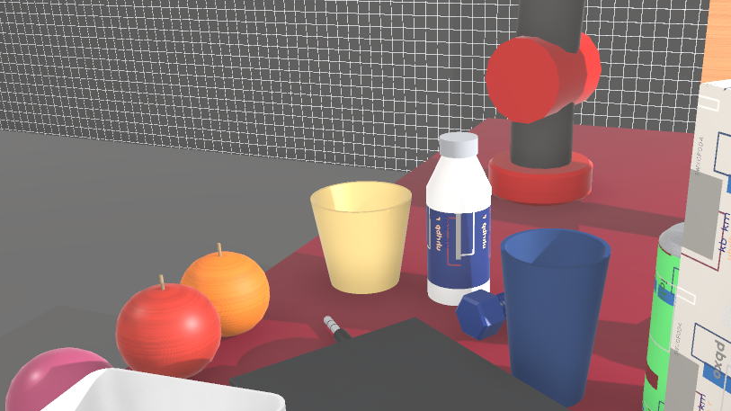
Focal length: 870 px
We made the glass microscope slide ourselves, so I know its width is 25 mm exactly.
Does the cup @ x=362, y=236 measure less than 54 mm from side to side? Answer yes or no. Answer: No
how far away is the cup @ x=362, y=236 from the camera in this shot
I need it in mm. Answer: 703 mm
